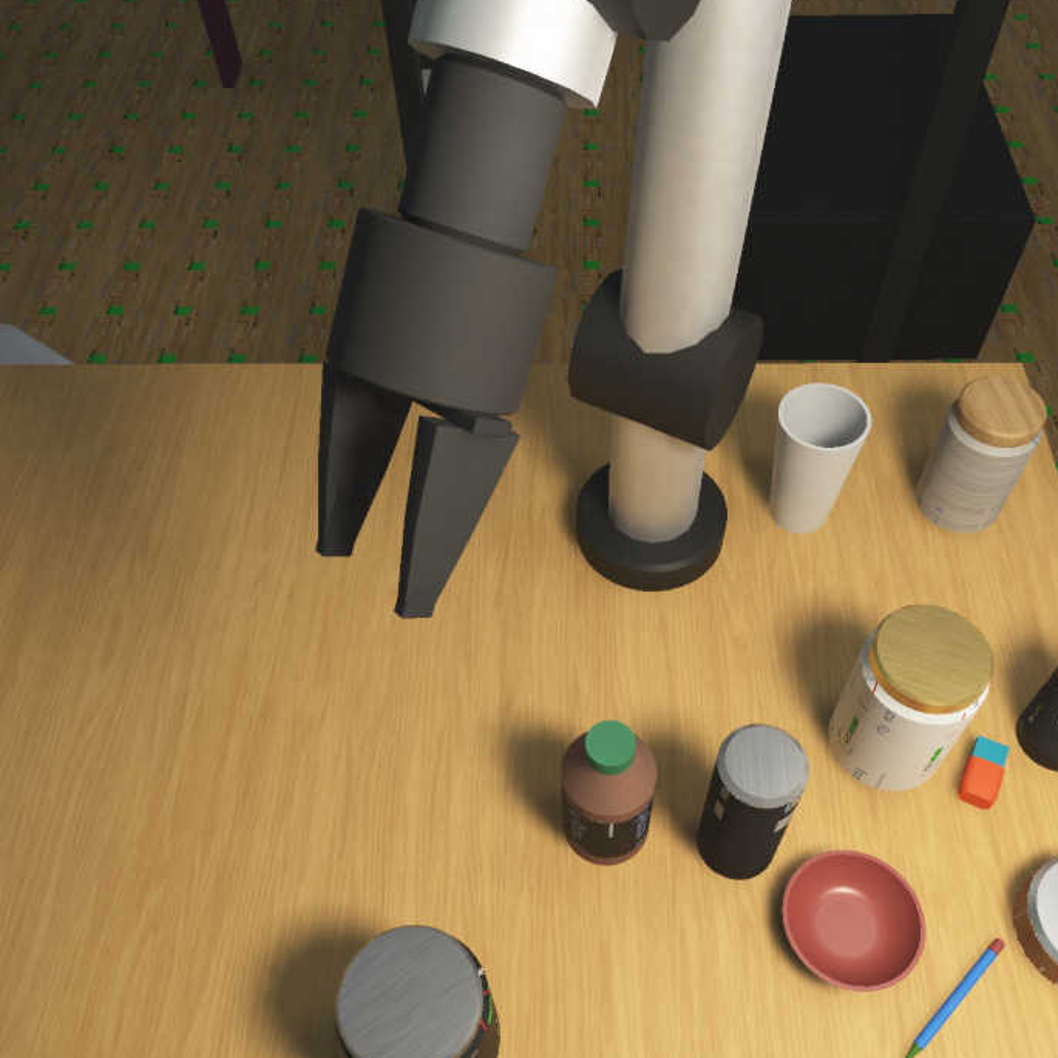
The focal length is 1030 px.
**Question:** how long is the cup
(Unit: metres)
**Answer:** approximately 0.12 metres

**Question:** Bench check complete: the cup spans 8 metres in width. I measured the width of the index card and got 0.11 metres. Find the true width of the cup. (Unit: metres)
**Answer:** 8 metres can't be right. It looks like about 0.06 metres.

